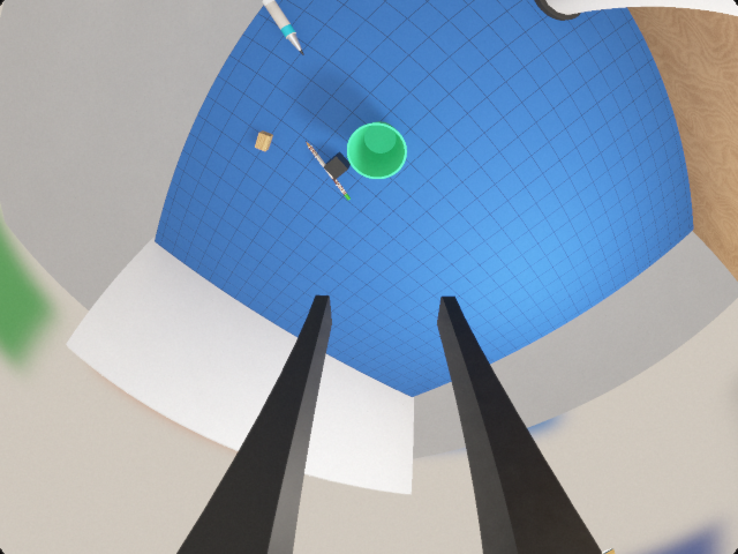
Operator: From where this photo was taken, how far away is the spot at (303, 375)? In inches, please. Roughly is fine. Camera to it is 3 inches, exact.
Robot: 3 inches
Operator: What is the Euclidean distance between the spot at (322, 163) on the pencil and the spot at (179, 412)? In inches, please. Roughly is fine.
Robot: 20 inches
